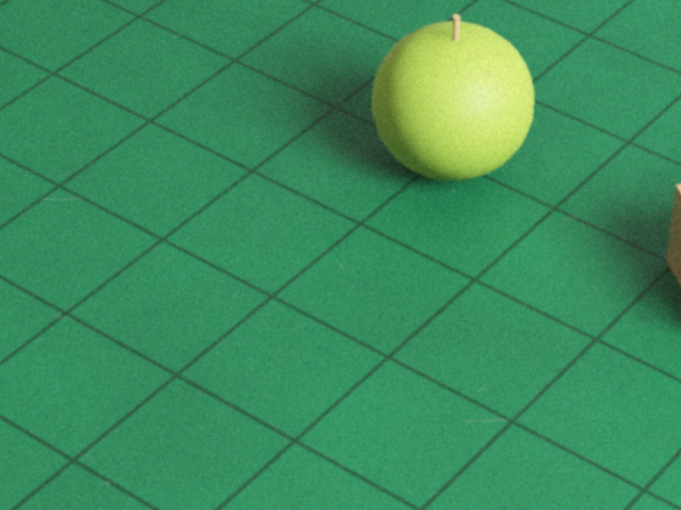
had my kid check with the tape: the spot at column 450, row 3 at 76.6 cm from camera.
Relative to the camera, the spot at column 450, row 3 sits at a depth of 76.6 cm.
